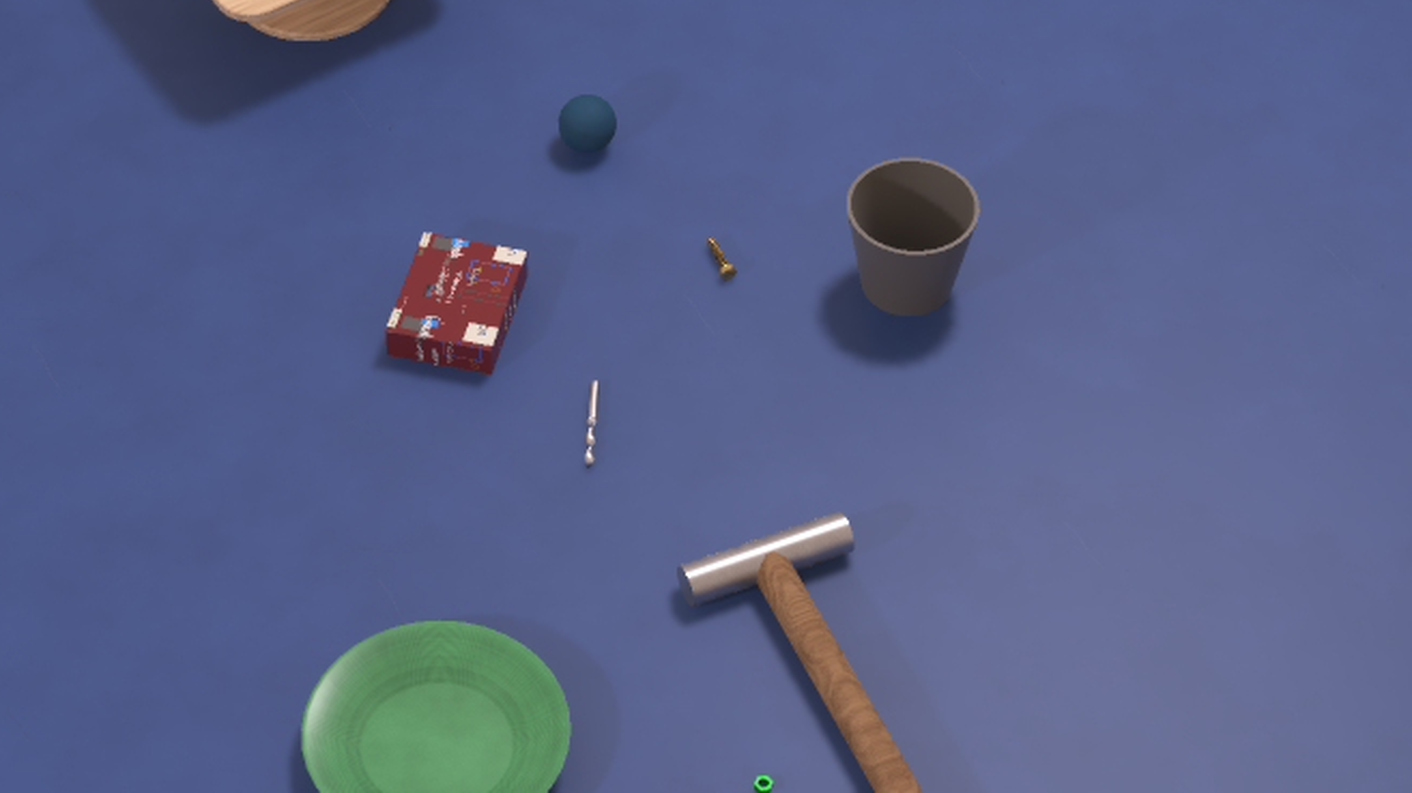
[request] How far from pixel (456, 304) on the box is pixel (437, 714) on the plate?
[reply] 0.32 meters.
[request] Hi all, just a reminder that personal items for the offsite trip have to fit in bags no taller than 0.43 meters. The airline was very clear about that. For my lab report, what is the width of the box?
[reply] 0.08 meters.
